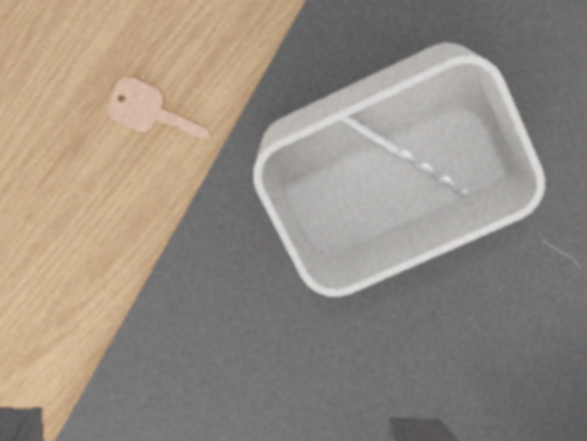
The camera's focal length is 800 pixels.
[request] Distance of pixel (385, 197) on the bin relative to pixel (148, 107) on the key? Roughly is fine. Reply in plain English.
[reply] Just about 12 cm.
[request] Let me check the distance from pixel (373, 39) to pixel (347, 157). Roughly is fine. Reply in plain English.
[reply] Straight line: 6 cm.
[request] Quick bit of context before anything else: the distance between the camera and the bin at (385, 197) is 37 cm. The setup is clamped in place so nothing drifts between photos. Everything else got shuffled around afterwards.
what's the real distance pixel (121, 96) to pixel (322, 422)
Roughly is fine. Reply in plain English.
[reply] 19 cm
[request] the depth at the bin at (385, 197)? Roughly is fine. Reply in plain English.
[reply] The depth is 37 cm.
